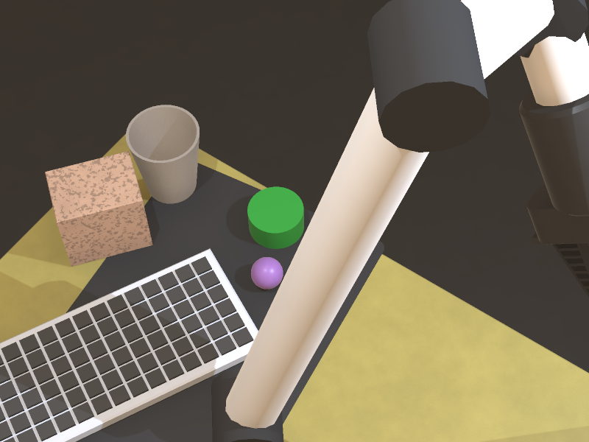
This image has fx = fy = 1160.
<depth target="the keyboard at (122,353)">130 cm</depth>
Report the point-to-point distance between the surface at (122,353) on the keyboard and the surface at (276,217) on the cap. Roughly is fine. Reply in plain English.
24 cm
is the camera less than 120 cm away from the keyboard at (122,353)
no
